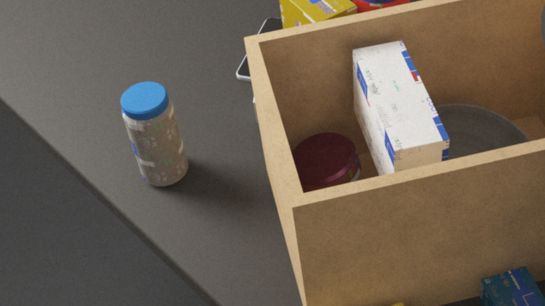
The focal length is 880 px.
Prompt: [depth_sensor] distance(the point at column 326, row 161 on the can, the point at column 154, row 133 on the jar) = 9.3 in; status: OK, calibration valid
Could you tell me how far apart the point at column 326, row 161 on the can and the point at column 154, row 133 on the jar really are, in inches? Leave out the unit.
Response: 9.3

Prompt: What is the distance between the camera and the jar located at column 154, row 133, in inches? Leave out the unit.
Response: 47.1

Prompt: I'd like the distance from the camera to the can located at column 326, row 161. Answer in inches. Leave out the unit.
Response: 45.6

